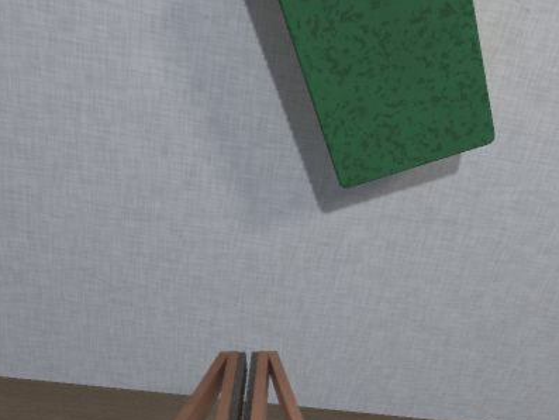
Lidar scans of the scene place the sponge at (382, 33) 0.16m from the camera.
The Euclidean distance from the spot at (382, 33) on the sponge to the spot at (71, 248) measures 0.15m.
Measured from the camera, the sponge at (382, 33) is 0.16m away.
